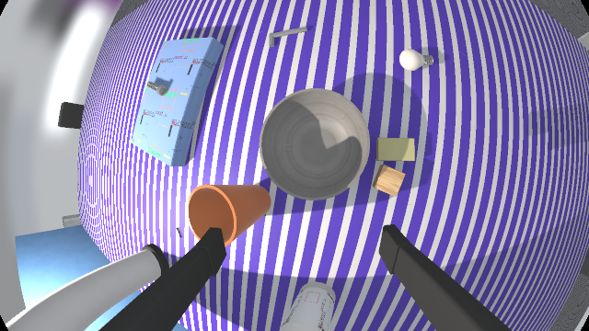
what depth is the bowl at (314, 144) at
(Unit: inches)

10.4

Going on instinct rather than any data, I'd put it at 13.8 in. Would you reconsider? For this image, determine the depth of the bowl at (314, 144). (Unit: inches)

10.4

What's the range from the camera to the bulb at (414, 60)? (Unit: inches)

7.9

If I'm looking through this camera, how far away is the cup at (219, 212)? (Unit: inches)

9.6

